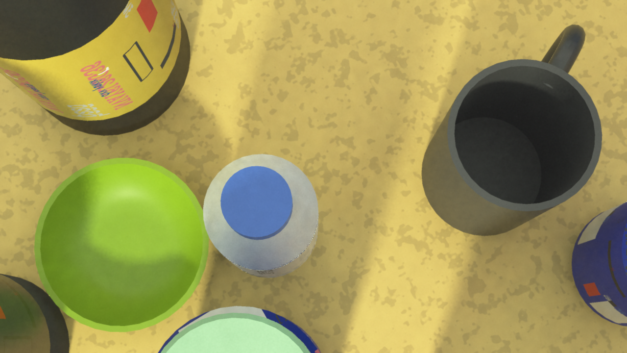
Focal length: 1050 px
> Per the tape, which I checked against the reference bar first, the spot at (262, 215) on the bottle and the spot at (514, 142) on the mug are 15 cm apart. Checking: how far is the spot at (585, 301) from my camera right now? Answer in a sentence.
The depth is 46.3 cm.
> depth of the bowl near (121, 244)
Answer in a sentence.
The depth is 47.1 cm.
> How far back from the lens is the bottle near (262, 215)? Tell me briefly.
37.9 cm.
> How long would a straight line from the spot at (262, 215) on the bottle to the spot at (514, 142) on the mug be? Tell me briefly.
According to the information above, 15 cm.
